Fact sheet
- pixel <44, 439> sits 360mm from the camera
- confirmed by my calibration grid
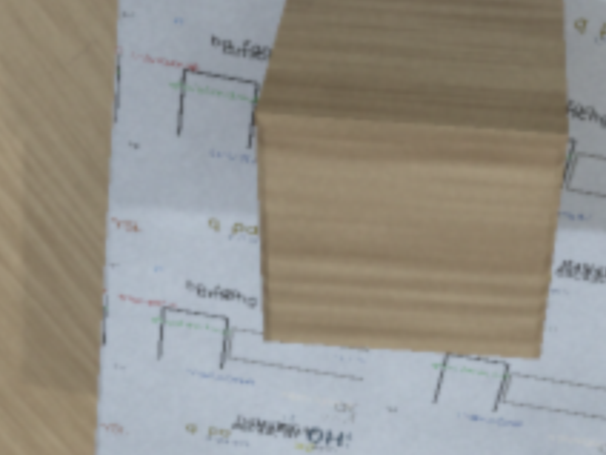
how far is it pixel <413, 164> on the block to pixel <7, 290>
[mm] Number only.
153
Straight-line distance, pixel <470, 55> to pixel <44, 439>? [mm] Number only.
188
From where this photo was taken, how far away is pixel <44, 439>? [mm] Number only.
360
